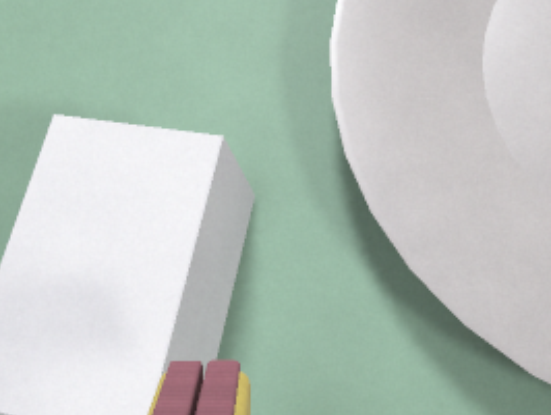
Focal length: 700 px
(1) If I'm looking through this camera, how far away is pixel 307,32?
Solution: about 27.8 cm
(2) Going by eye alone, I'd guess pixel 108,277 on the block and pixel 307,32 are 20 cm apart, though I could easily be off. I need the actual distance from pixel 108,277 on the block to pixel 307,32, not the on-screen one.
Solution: about 13.3 cm
